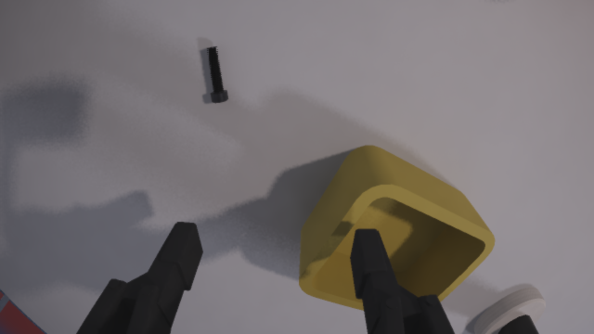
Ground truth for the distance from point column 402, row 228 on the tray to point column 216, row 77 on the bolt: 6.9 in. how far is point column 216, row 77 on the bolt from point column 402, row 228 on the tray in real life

6.9 in

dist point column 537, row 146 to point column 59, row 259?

20.4 in

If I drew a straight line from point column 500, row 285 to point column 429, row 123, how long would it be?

9.2 in

